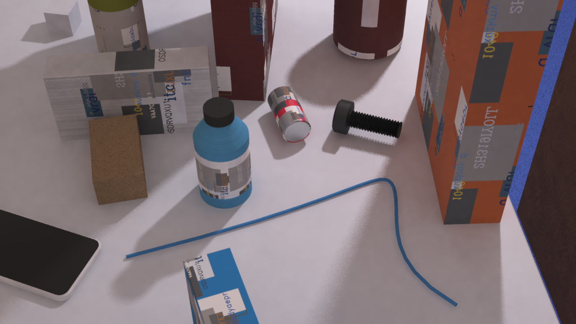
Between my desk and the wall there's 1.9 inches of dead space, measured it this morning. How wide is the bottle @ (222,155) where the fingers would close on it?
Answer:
2.1 inches.
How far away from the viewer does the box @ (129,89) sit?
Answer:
34.2 inches.
